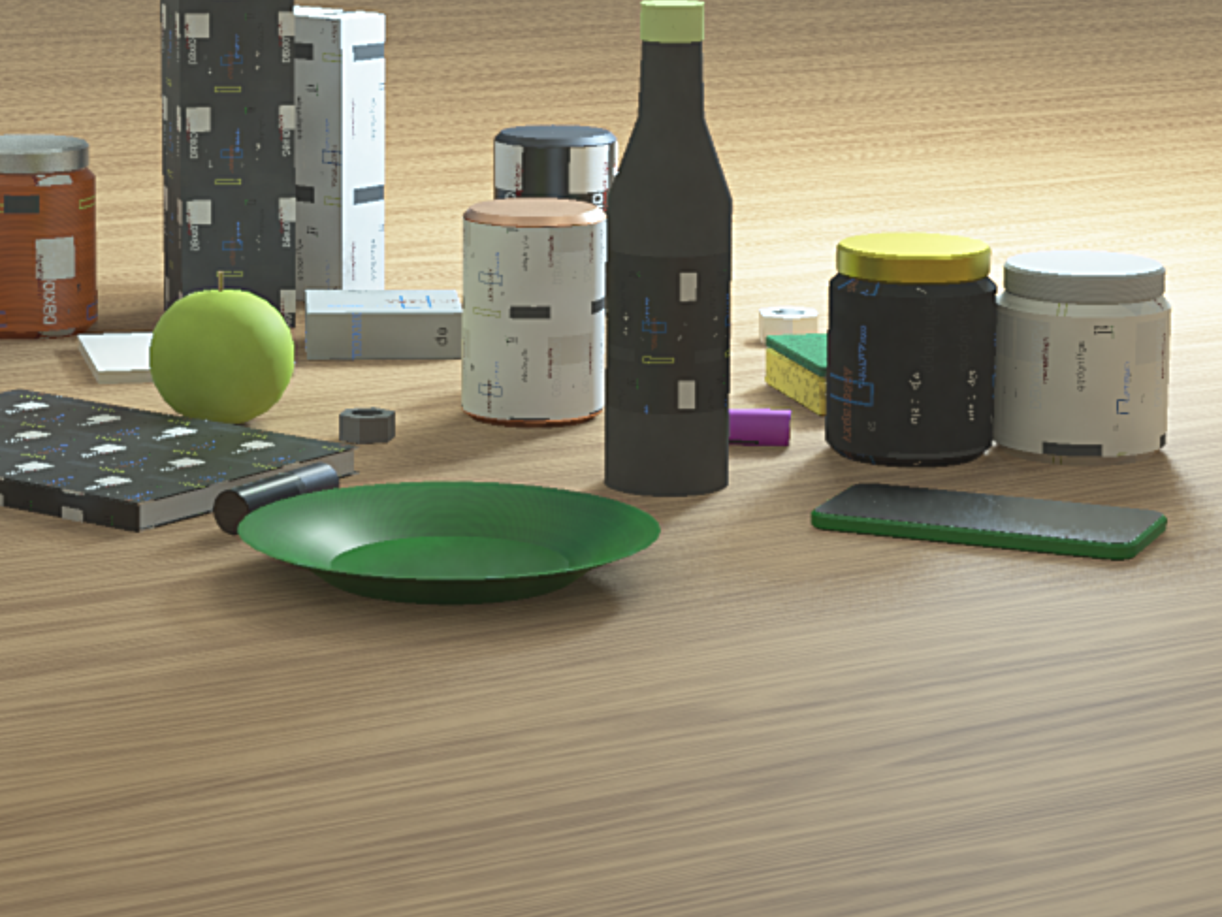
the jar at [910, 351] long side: 0.12 m.
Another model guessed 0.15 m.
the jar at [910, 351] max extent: 0.12 m.
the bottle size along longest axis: 0.23 m.
